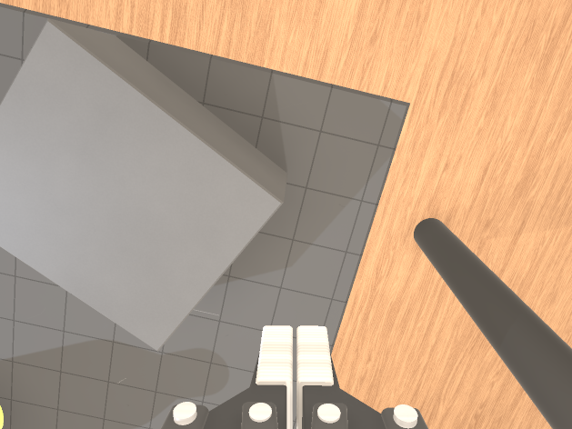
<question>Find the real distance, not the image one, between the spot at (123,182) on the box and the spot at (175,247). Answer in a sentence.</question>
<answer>It comes to 35 mm.</answer>
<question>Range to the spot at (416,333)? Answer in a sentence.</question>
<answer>Its depth is about 1244 mm.</answer>
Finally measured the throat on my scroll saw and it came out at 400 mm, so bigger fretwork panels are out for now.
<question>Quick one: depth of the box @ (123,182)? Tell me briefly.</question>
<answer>Estimated at 172 mm.</answer>
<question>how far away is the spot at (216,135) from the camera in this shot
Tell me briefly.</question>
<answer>Looks like 187 mm.</answer>
